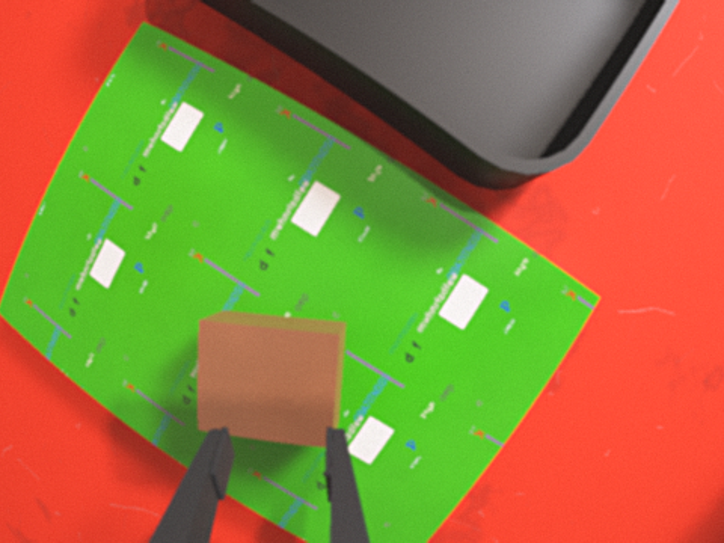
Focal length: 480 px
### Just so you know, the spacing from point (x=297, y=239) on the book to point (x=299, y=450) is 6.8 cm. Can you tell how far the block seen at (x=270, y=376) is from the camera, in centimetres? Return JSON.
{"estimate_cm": 12.6}

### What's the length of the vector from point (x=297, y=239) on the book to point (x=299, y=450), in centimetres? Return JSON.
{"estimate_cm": 6.8}

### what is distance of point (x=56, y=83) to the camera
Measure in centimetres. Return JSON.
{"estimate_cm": 16.2}

